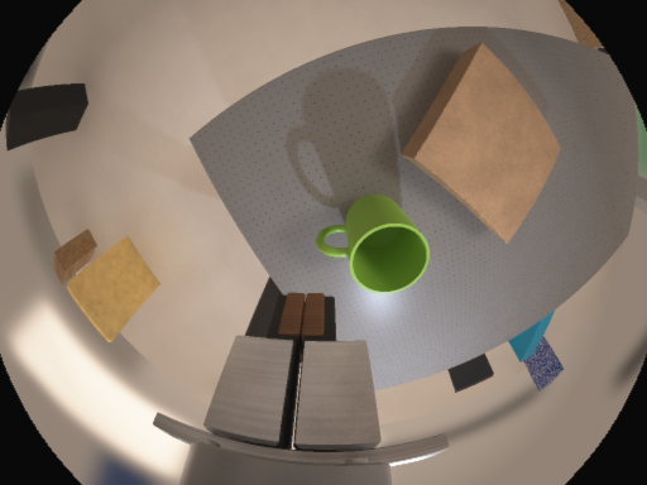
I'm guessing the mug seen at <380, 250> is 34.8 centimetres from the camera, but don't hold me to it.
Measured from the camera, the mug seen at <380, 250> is 29.6 centimetres away.
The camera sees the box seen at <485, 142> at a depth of 18.1 centimetres.
